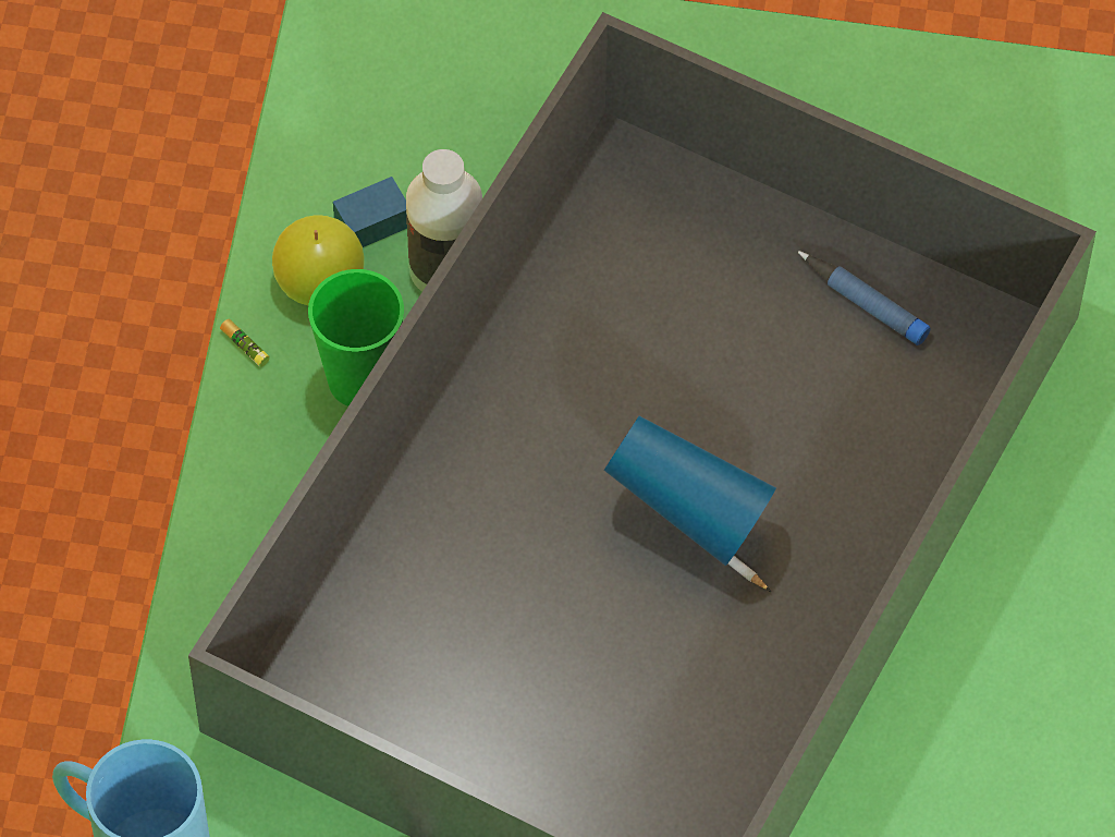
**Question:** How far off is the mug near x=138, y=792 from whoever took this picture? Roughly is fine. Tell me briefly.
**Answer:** About 3 m from the camera.

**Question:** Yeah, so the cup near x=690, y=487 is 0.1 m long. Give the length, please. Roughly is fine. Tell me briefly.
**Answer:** You said it's 0.1 m.

